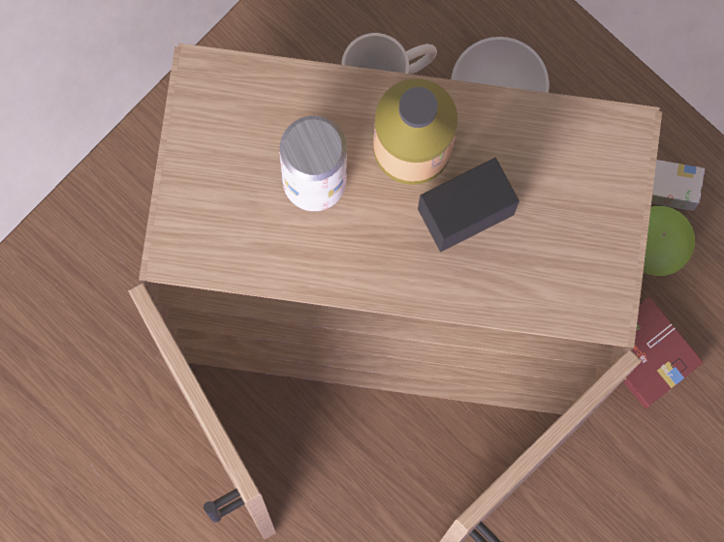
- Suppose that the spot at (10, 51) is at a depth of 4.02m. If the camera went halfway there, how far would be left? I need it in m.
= 2.01
